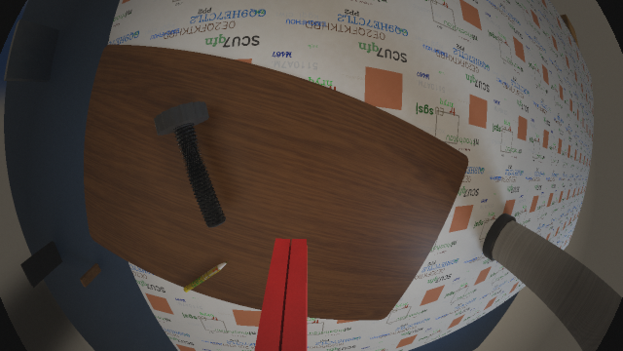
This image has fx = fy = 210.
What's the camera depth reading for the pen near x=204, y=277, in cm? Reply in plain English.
Roughly 20.4 centimeters.
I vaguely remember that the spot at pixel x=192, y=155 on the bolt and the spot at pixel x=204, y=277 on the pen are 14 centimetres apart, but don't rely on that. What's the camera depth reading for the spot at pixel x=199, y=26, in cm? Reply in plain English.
14.8 centimeters.
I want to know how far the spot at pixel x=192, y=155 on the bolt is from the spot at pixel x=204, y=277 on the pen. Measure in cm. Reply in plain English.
It's about 15 centimeters.
